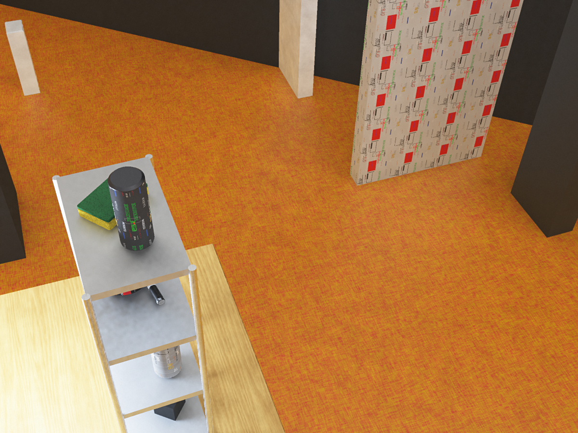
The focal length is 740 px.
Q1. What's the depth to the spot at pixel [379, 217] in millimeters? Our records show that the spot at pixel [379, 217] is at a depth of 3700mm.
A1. 3700mm

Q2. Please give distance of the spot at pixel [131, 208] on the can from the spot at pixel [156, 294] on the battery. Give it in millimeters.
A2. ~341mm

